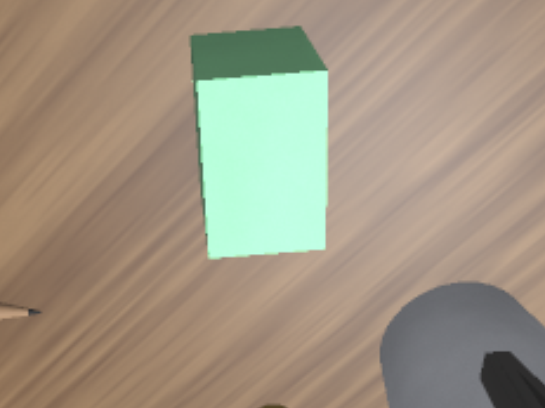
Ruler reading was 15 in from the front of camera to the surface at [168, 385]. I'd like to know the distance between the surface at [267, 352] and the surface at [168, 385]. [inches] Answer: 1.9 in
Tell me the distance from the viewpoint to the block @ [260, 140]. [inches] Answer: It's 10.8 in away.
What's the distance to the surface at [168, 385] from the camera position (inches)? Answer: You said it's 15 in.
